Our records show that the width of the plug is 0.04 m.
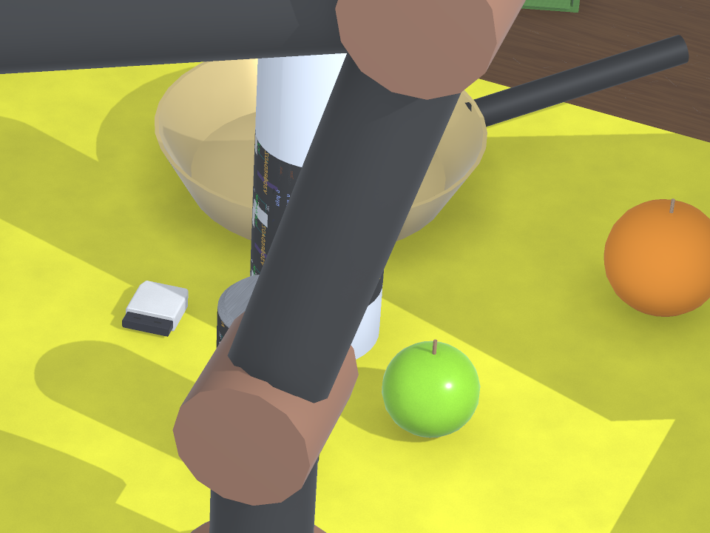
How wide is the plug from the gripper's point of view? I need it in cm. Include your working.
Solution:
Real size = 4.0 cm (given)
So the width is 4.0 cm.
